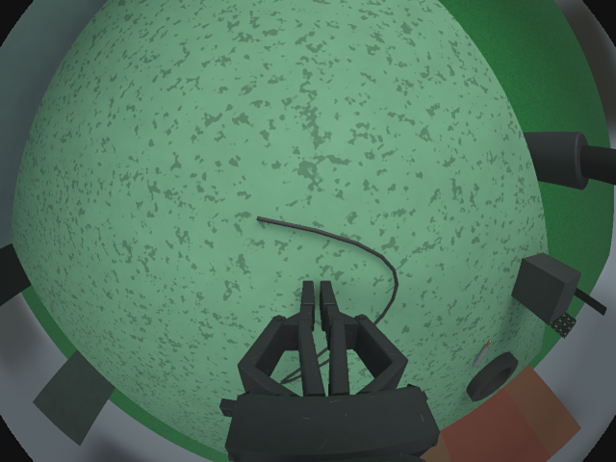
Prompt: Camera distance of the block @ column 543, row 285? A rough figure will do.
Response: Roughly 6 in.

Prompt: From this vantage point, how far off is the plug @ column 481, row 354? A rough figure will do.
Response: Roughly 9 in.

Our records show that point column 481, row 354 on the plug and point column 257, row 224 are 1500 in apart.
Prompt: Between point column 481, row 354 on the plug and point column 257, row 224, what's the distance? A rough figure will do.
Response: That 1500 in doesn't fit this picture. I'd estimate 14 in.

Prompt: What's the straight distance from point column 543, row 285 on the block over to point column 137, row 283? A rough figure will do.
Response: Roughly 18 in.

